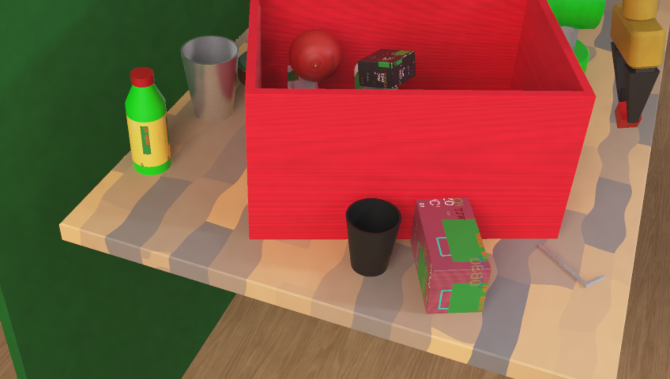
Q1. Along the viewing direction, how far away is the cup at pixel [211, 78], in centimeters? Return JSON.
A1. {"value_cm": 124.5}

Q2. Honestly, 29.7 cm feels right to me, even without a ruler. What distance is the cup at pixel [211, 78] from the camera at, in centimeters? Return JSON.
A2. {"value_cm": 124.5}

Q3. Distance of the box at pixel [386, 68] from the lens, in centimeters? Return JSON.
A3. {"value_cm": 106.5}

